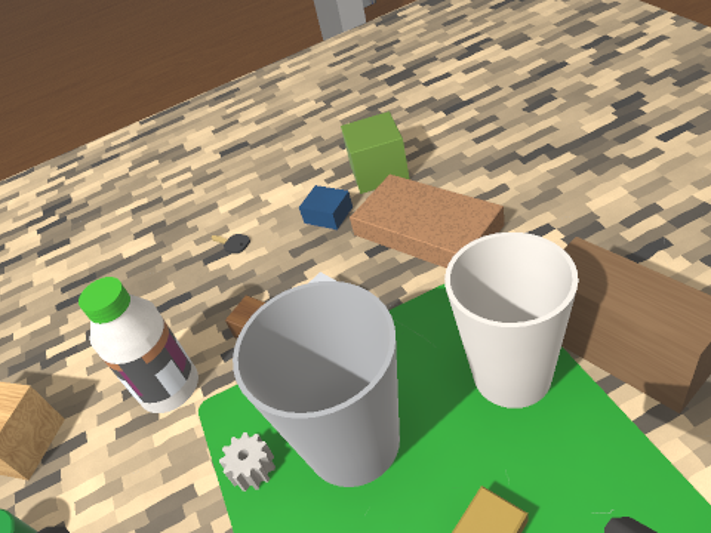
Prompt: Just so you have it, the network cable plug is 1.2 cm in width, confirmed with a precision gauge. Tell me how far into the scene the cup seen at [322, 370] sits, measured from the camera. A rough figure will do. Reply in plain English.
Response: Maybe 41 cm.

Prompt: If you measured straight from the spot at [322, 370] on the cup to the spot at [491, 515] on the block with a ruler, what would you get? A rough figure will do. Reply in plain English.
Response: roughly 13 cm

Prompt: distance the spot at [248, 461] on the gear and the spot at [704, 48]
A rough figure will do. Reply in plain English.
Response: They're about 60 cm apart.

